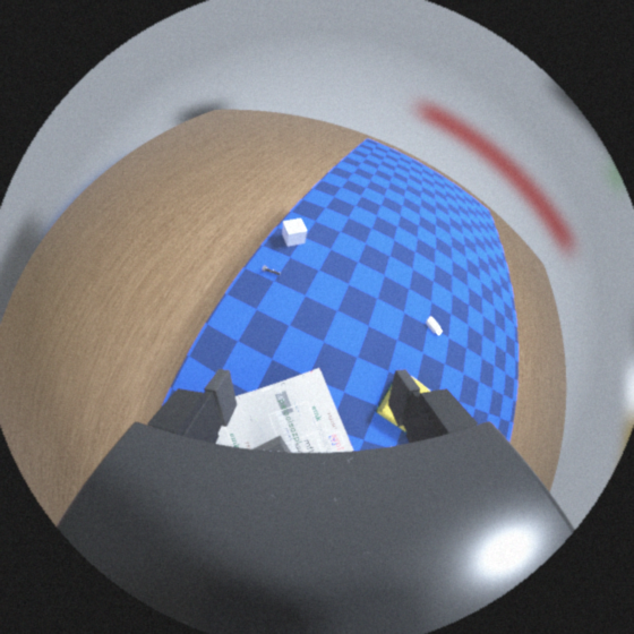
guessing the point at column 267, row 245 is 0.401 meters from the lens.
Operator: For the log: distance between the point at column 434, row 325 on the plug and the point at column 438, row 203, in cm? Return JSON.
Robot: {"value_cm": 51.4}
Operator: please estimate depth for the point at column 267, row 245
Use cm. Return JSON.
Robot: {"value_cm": 36.5}
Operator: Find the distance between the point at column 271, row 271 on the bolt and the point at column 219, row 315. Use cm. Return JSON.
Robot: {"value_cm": 11.2}
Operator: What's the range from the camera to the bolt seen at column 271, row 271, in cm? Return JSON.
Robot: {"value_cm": 33.7}
